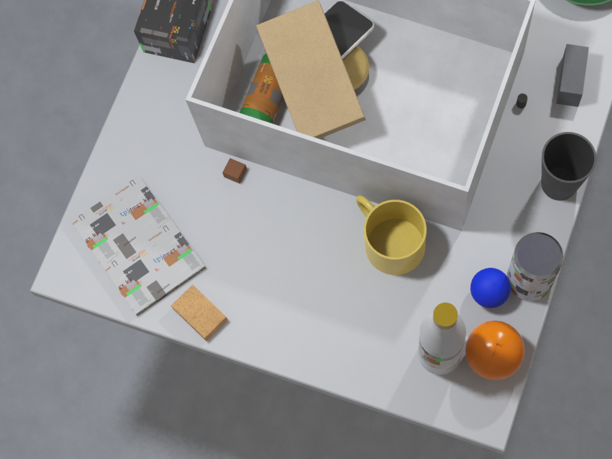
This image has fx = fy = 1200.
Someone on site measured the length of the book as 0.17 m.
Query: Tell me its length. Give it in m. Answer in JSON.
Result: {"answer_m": 0.17}
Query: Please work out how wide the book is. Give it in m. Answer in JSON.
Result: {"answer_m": 0.11}
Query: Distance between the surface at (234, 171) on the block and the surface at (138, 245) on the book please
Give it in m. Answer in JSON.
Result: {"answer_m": 0.17}
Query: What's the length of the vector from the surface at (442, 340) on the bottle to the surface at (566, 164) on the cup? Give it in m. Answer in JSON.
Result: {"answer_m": 0.37}
